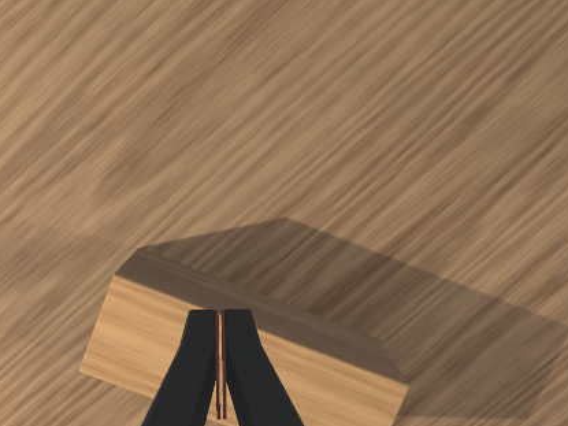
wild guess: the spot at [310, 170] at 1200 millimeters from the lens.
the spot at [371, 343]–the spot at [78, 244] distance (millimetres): 166
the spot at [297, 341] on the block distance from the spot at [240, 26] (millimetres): 162
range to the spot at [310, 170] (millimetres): 326
